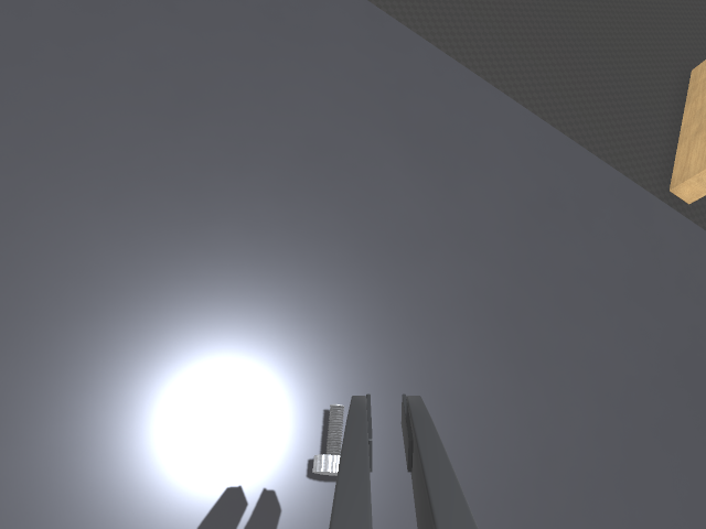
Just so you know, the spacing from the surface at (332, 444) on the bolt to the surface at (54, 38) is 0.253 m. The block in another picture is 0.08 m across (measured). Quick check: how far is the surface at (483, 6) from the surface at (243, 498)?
I get 1.611 m.
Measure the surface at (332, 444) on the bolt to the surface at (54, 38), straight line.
No need to estimate: it's 0.253 m.
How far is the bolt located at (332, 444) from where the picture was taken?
It's 0.264 m away.
